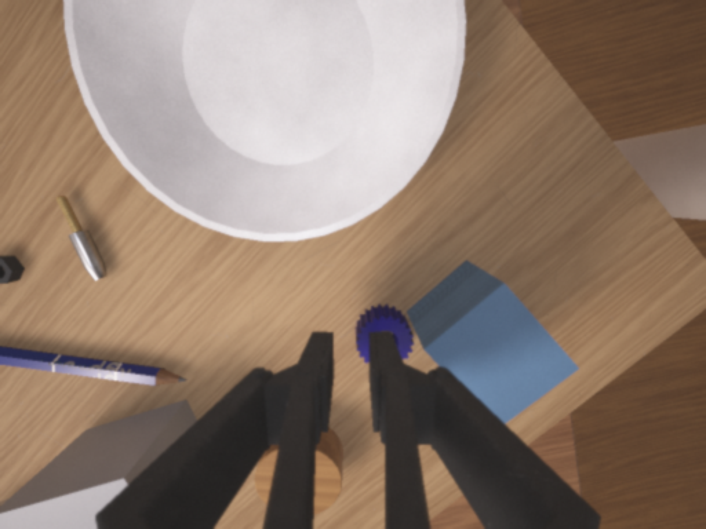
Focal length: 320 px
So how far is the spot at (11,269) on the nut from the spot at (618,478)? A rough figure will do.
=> About 1.51 metres.
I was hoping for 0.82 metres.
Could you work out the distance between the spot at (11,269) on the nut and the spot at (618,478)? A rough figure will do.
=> About 1.51 metres.
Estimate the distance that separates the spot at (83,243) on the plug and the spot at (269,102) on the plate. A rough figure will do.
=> About 0.11 metres.
